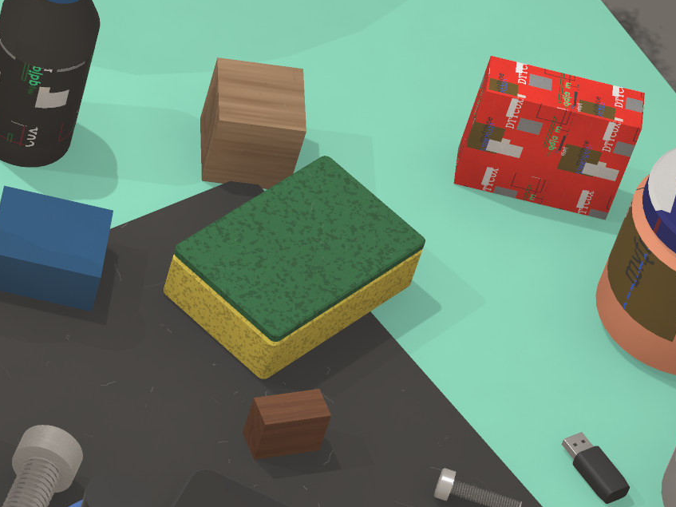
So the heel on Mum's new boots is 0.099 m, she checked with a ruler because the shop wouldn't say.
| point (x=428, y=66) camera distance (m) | 2.22 |
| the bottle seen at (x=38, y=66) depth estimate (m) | 2.04 |
